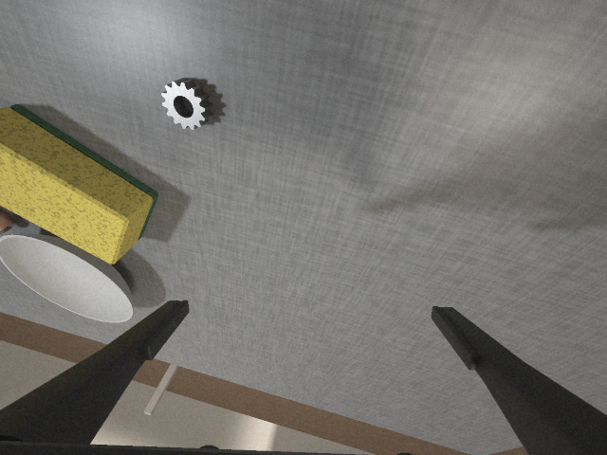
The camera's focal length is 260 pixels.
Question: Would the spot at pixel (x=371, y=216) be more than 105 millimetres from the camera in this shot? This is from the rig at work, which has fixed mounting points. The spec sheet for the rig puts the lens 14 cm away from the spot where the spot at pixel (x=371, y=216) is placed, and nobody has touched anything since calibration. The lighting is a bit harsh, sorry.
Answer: yes

